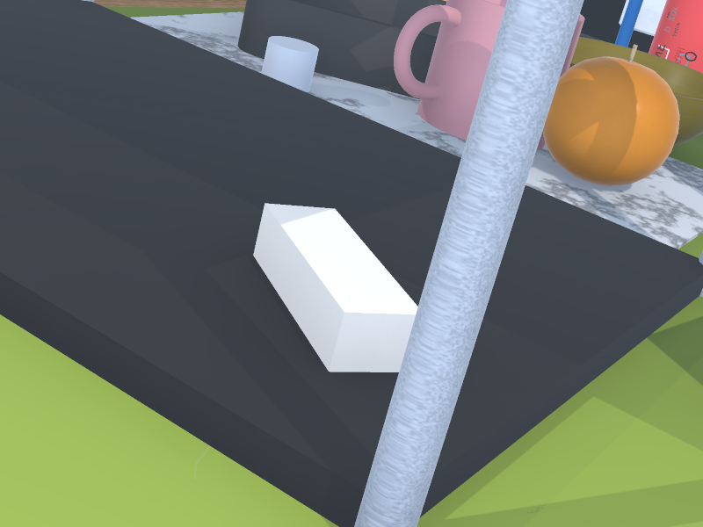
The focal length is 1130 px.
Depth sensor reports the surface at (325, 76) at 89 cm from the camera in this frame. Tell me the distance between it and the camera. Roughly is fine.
89 cm

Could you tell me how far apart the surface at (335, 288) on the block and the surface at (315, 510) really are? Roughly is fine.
around 9 cm

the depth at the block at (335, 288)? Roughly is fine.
around 43 cm

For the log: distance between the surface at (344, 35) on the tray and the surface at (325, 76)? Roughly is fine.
around 4 cm

